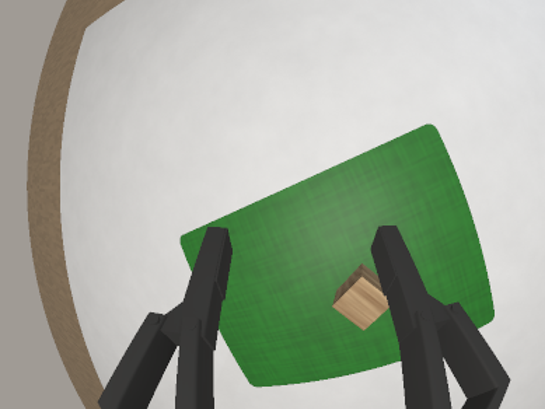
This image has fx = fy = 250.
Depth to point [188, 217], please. 315 millimeters.
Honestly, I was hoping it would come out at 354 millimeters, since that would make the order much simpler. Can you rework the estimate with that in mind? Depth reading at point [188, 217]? 315 millimeters.
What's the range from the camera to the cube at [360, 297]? 209 millimeters.
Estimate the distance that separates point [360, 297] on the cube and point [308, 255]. 74 millimeters.
